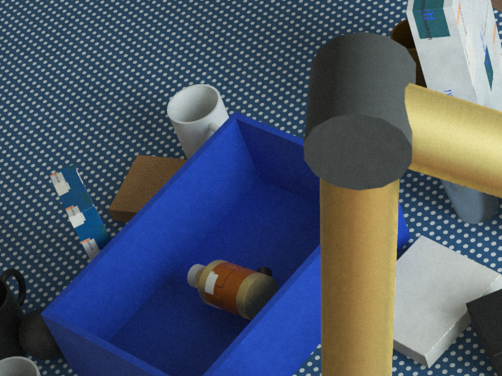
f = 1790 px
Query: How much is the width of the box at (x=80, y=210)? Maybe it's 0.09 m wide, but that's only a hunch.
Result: Something like 0.03 m.
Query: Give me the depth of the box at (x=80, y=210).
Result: It's 2.23 m away.
